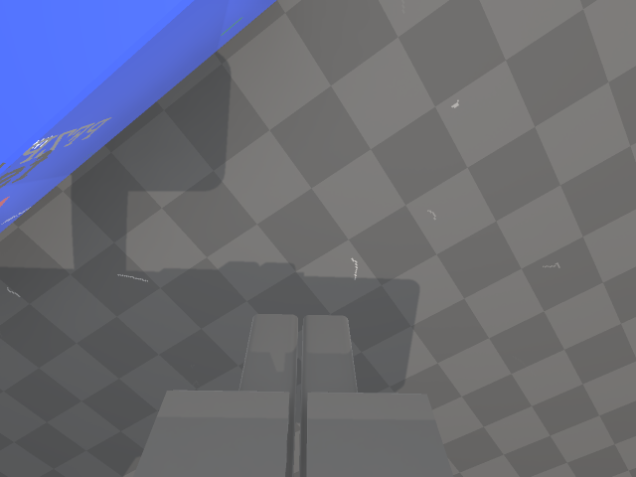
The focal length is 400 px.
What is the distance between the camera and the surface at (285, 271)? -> 13.5 cm.
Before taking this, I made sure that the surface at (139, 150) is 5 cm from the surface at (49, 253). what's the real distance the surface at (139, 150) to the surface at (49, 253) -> 5 cm.
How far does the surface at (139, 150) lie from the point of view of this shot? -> 11.7 cm.
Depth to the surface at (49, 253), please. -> 13.1 cm.
